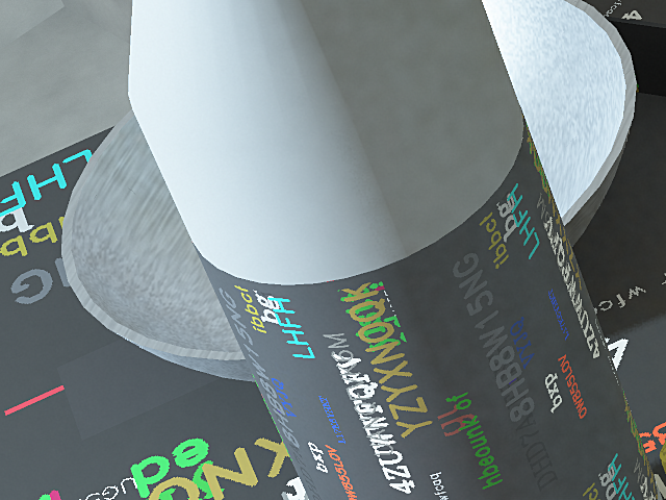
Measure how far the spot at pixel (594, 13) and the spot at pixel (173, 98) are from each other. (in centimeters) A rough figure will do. 28 centimeters
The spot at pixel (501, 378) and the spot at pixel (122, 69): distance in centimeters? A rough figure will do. 156 centimeters
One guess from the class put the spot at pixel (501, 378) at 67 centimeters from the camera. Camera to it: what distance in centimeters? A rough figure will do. 66 centimeters
